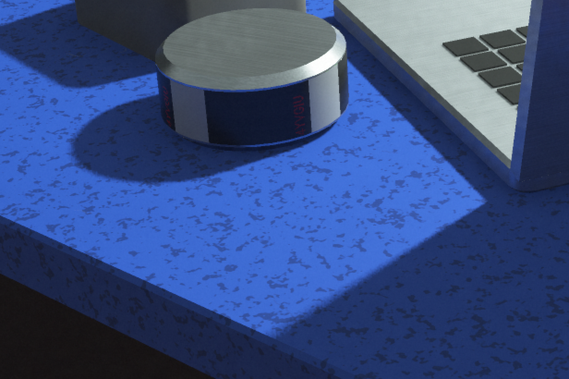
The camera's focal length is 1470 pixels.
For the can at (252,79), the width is 8 cm.
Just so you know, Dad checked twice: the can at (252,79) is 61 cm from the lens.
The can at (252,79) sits 61 cm from the camera.
